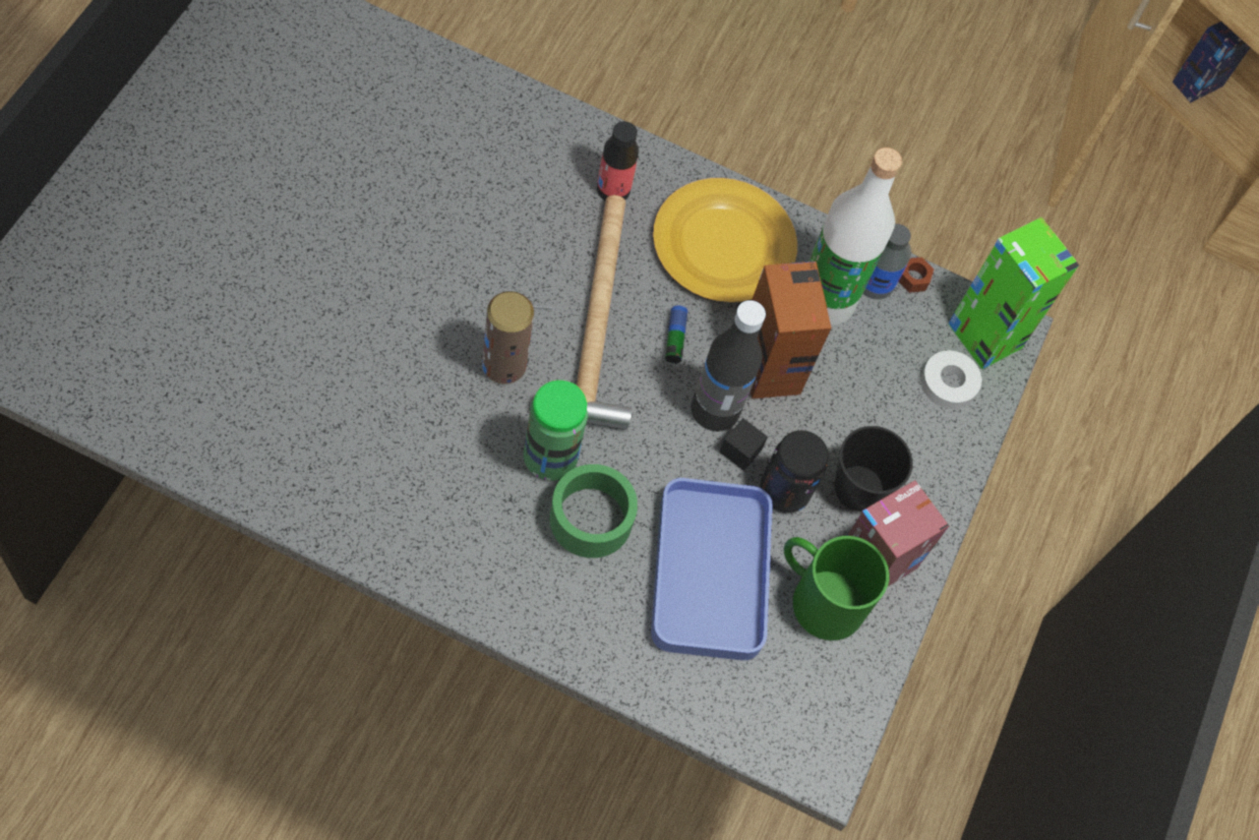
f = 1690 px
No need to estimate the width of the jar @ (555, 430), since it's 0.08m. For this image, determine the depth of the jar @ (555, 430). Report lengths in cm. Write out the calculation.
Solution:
Physical size ≈ 8.0 cm (given)
Opposite edges: (527, 425), (582, 434)
Size in the image = √((582 - 527)² + (434 - 425)²) = 56 px
Distance from the camera = focal length × physical size / size in the image = 1690 × 8.0 / 56 = 241.4 cm
